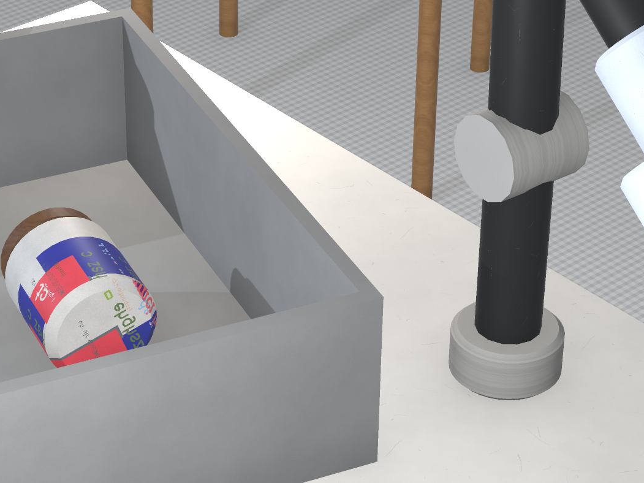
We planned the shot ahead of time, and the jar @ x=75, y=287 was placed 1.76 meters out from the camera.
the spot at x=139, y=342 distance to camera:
1.8 meters
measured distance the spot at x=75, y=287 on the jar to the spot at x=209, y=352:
0.19 meters
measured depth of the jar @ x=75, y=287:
1.76 meters
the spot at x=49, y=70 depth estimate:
2.02 meters
